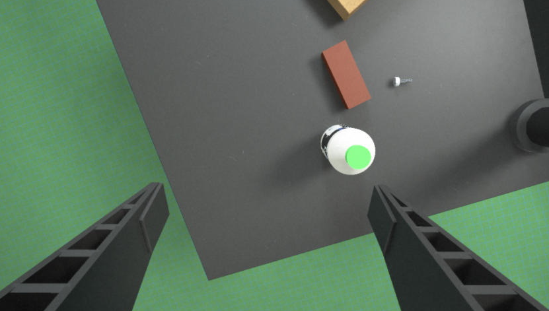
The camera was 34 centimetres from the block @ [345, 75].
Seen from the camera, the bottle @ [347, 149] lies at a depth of 27 centimetres.
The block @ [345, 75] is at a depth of 34 centimetres.
